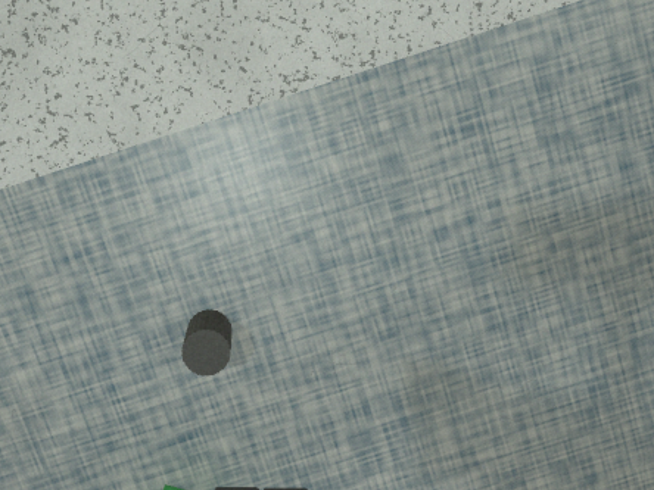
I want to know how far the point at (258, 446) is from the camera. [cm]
36.3 centimeters.

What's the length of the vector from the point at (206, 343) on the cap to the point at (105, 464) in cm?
9.3 centimeters.

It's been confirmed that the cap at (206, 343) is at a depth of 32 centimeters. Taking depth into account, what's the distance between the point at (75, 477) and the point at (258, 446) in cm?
9 centimeters.

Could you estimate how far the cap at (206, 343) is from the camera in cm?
32 centimeters.

